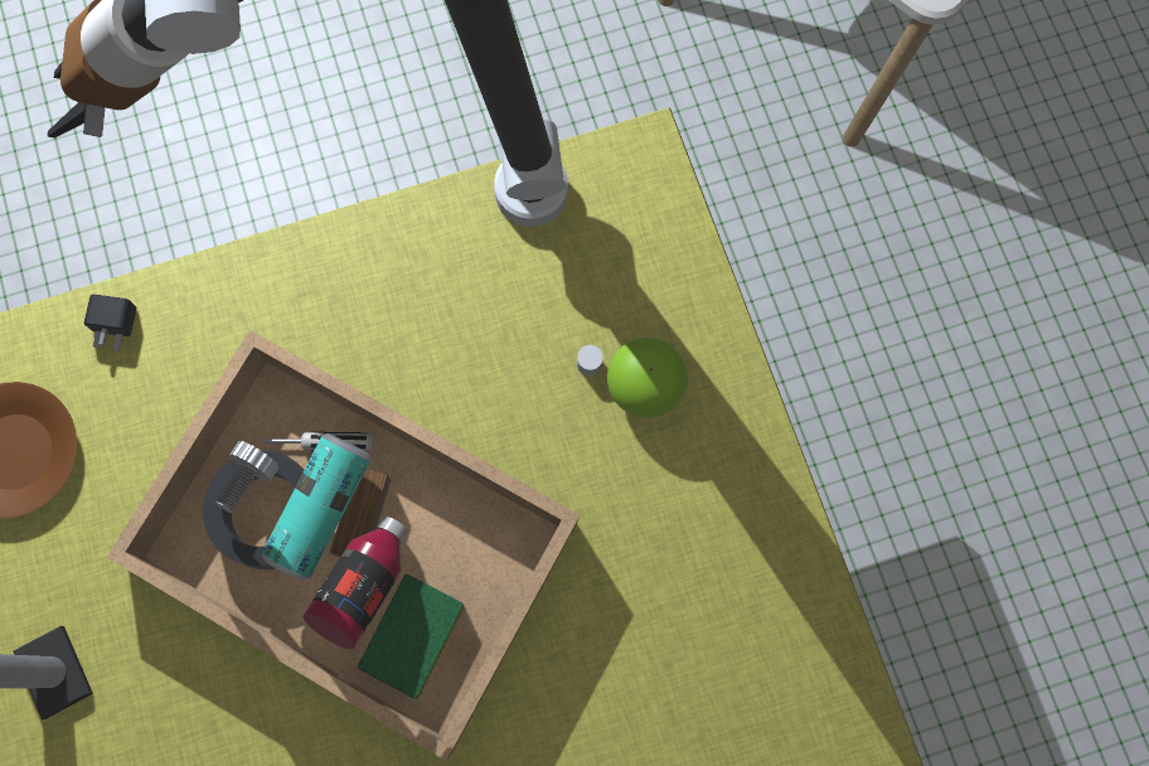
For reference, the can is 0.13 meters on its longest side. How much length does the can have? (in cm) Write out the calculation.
Actual span ≈ 13.0 cm (as stated)
No estimate is needed, so the answer is 13.0 cm.
